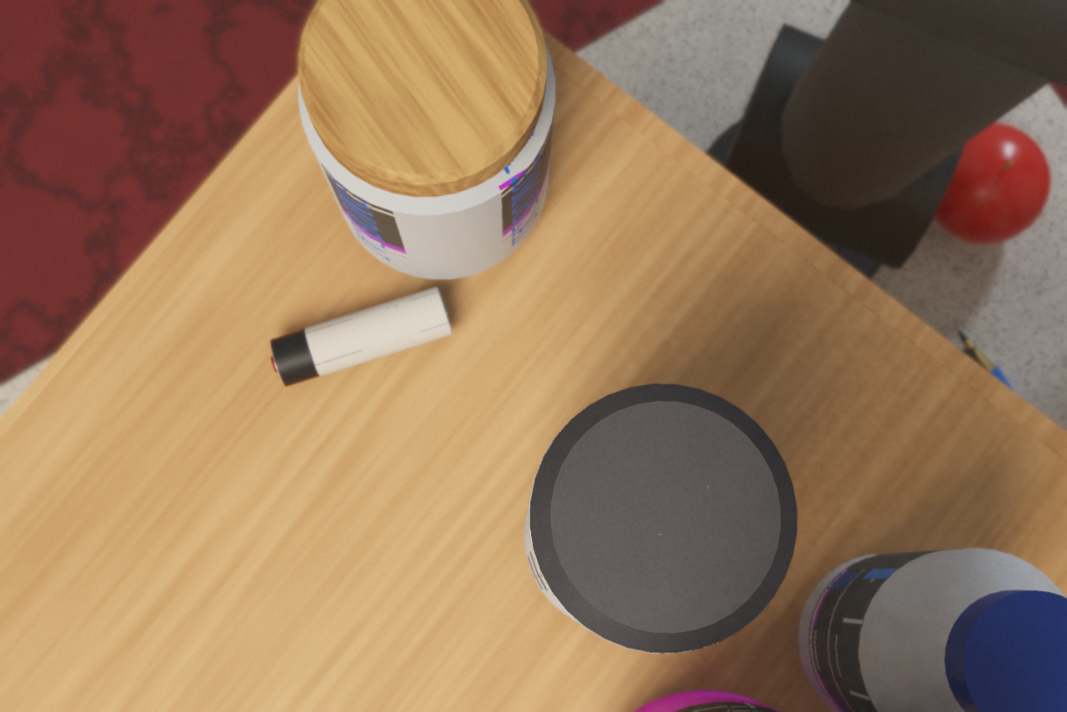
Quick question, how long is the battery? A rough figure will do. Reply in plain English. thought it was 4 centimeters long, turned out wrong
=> Around 5 centimeters, longest side.
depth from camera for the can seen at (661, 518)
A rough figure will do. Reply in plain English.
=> Close to 28 centimeters.
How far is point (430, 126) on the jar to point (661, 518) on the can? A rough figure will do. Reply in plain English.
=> Roughly 11 centimeters in a straight line.
